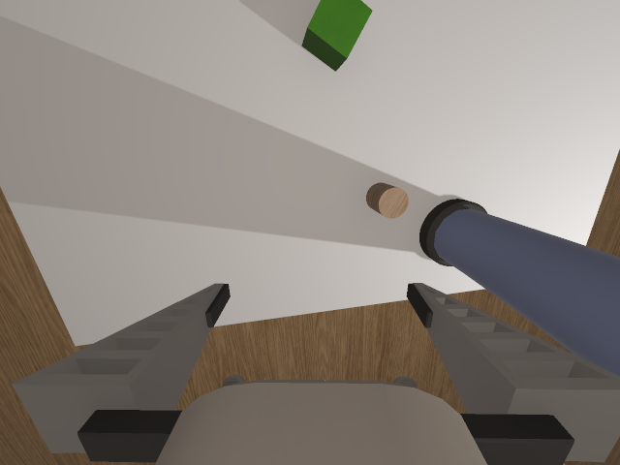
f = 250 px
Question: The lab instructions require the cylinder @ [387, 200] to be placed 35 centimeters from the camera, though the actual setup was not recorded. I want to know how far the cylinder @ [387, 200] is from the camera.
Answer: 27 centimeters.

